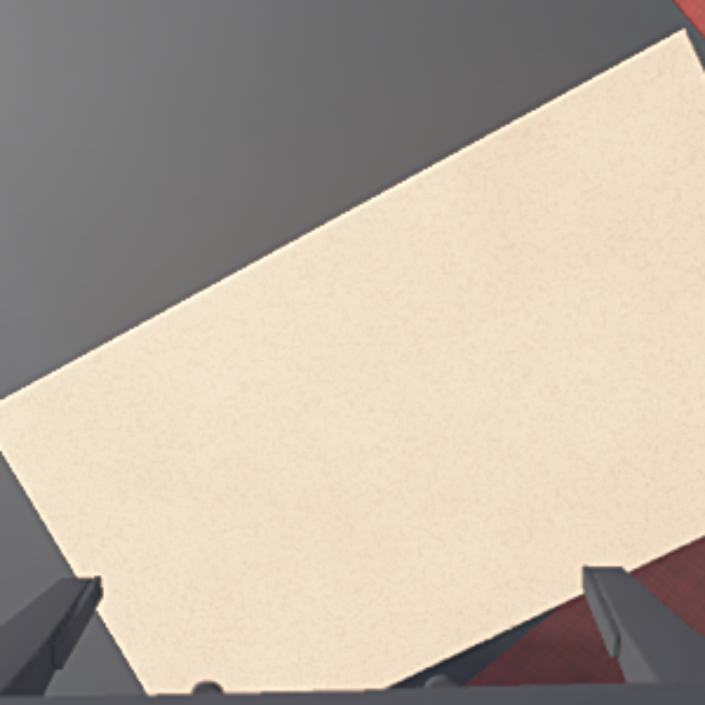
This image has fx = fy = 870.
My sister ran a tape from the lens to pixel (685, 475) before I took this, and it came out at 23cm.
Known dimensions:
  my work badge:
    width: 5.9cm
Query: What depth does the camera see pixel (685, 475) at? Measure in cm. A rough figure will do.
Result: 23cm
